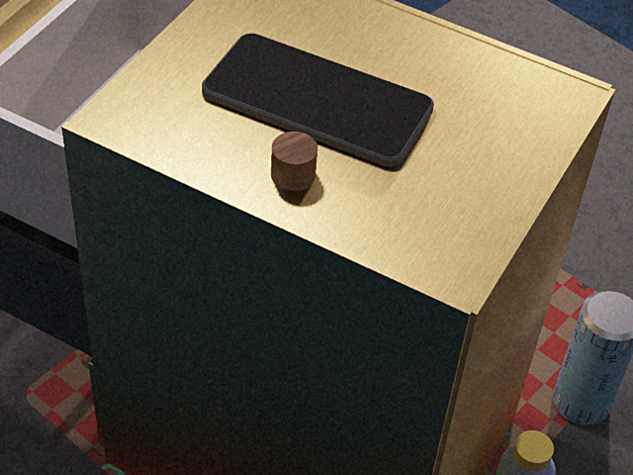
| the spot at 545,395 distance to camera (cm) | 116.2 |
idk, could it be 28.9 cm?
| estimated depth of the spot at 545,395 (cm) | 116.2 |
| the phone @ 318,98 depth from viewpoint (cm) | 81.2 |
